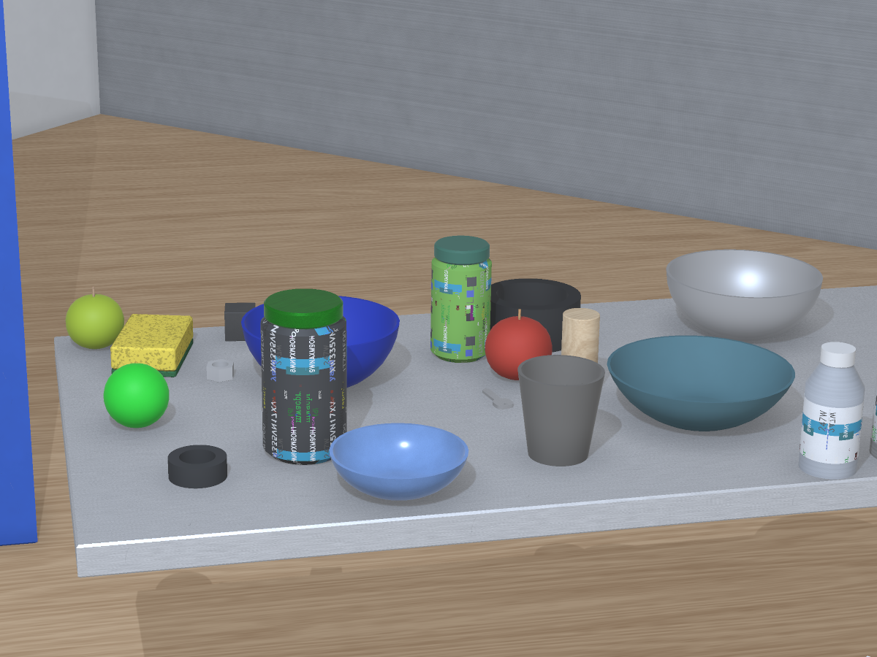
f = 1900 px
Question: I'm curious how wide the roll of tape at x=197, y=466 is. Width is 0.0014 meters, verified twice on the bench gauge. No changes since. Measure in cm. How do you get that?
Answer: 0.0014 meters can't be right, so I'll go by the picture.
Depth ≈ 166.0 cm
Opposite edges: (168, 466), (226, 466)
Size in the image = 226 - 168 = 58 px
Physical size = depth * size in the image / focal length = 166.0 * 58 / 1900 = 5.1 cm
